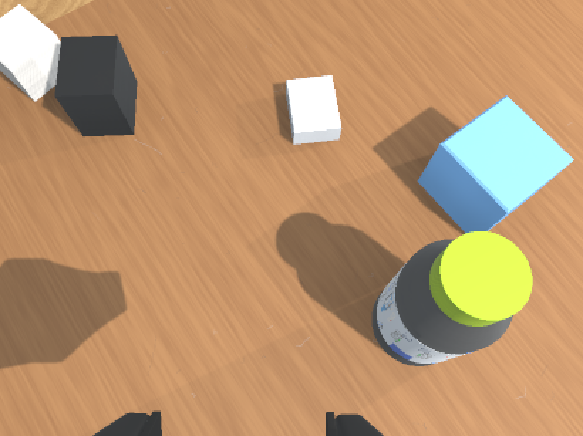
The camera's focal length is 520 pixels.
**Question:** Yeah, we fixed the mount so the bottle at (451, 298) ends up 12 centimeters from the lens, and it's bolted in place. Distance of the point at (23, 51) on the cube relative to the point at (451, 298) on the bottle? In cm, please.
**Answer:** 17.8 cm

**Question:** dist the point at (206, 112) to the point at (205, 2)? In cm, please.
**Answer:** 5.7 cm

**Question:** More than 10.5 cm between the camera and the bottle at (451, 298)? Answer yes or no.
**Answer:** yes

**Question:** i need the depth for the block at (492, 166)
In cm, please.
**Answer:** 17.3 cm

